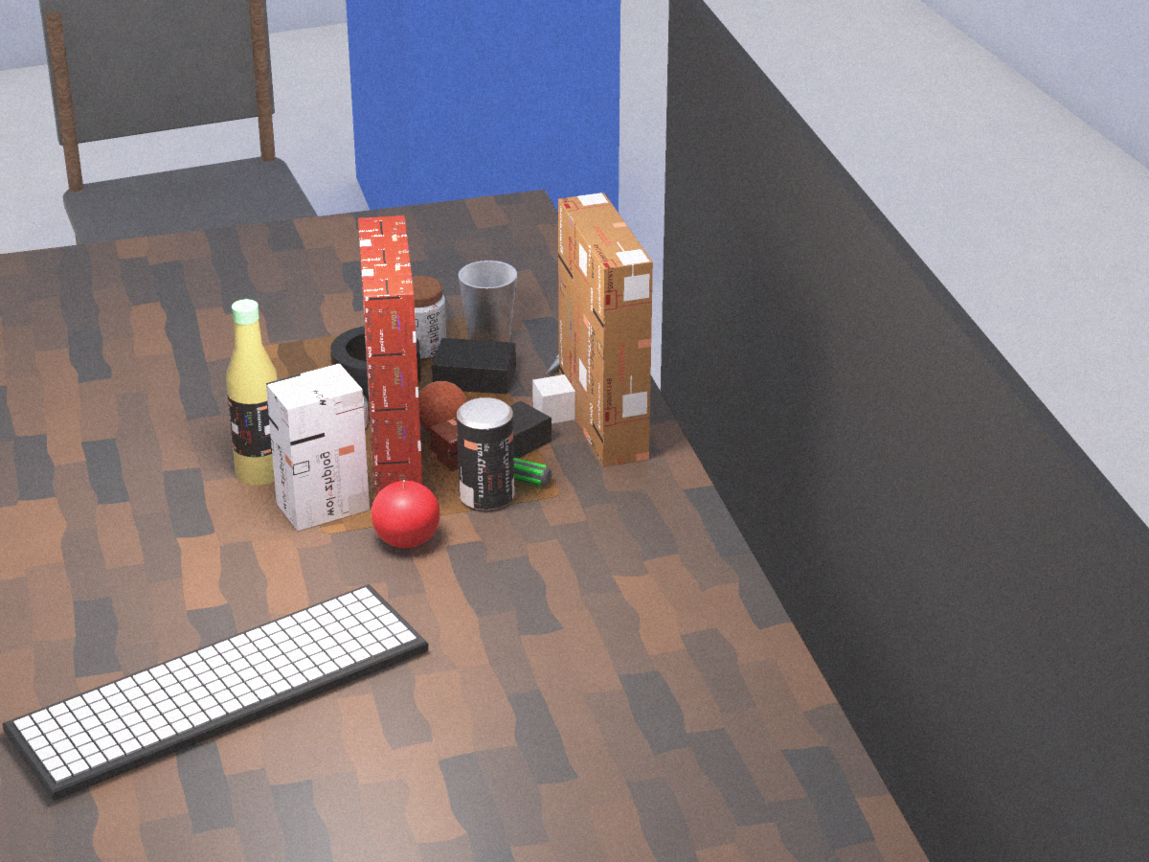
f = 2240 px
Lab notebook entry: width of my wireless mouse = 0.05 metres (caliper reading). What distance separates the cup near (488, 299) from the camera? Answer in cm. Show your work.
True size ≈ 6.6 cm
Opposite edges: (462, 301), (513, 301)
Apparent size = 513 - 462 = 51 px
Distance = focal length × true size / apparent size = 2240 × 6.6 / 51 = 289.9 cm
